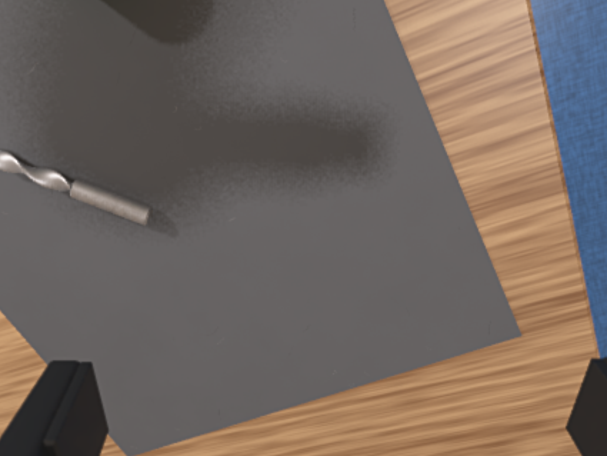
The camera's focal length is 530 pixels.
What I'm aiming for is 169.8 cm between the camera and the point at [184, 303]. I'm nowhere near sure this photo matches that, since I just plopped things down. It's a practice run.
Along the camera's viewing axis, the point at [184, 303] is 28.1 cm out.
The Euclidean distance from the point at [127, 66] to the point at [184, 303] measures 12.4 cm.
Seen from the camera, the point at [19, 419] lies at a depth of 8.3 cm.
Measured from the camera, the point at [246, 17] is 21.6 cm away.
